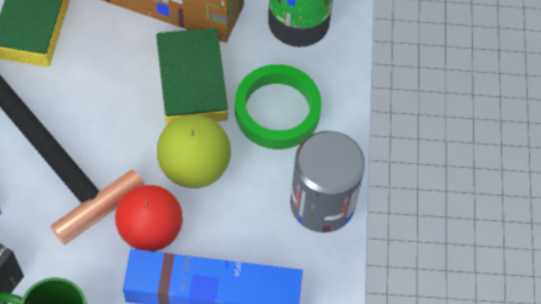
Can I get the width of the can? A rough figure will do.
7 cm

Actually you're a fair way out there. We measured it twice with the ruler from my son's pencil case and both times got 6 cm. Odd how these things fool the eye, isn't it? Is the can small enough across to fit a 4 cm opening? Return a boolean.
false

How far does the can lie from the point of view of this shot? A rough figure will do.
101 cm

